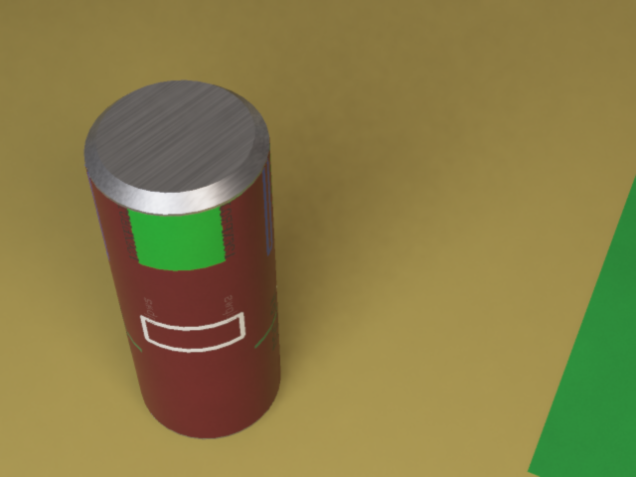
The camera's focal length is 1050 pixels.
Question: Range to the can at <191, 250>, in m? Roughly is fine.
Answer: It's roughly 0.3 m from the lens.

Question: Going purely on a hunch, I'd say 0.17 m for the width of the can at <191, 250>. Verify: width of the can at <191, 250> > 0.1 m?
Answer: no

